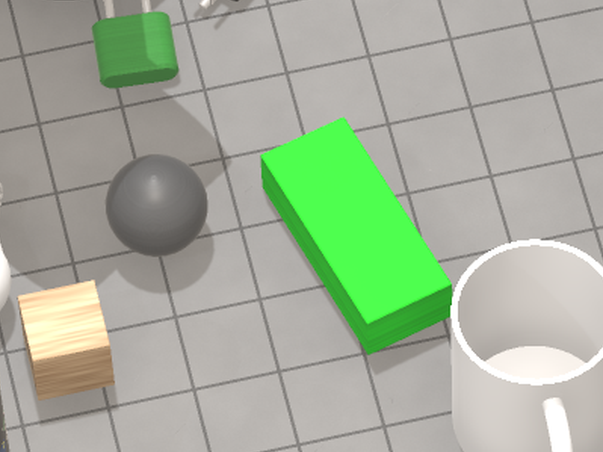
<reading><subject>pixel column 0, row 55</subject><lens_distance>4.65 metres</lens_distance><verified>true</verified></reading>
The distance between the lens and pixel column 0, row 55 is 4.65 metres.
